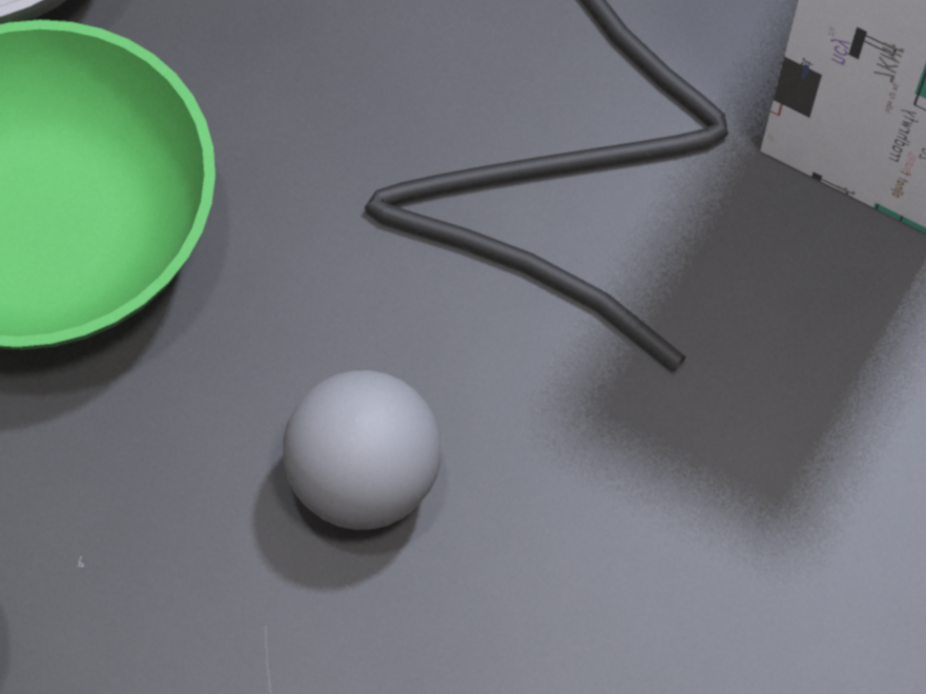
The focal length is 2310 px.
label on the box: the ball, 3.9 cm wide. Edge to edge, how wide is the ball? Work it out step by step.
Real size = 3.9 cm, as given
So the width is 3.9 cm.
